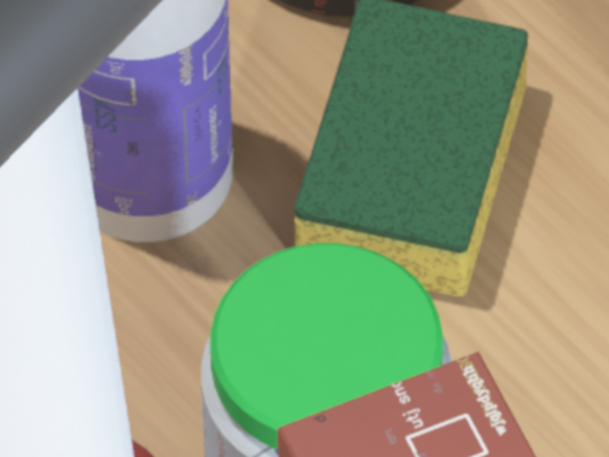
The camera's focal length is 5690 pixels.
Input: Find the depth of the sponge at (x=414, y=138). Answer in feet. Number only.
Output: 6
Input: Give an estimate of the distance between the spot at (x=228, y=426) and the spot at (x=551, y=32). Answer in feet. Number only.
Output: 0.9
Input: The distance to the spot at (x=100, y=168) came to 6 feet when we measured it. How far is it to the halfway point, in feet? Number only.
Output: 3
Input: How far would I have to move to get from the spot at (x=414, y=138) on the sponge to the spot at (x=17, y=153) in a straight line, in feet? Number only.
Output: 2
